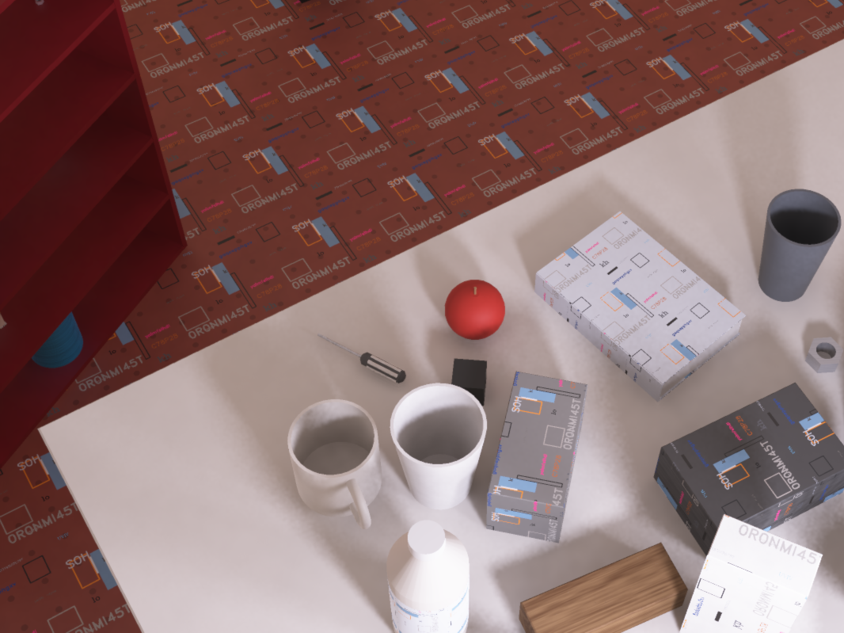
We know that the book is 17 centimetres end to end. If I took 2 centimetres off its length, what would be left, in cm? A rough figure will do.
15 centimetres
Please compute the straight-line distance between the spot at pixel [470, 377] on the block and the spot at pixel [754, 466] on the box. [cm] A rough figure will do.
approximately 26 centimetres
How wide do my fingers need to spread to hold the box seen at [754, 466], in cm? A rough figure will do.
approximately 10 centimetres
